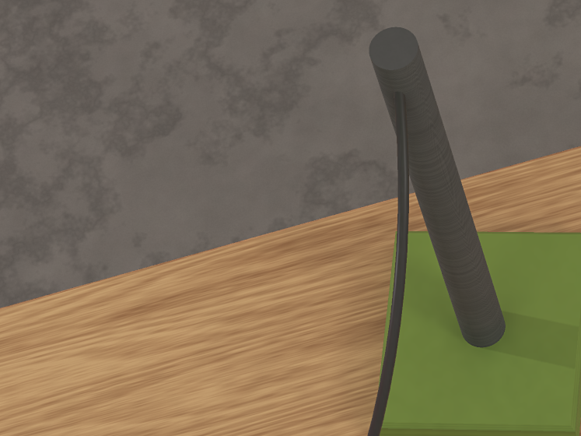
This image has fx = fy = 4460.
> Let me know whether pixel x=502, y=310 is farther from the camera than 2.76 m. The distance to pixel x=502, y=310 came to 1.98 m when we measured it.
no
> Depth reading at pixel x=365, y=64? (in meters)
3.04 m
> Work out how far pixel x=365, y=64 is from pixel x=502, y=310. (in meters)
1.07 m
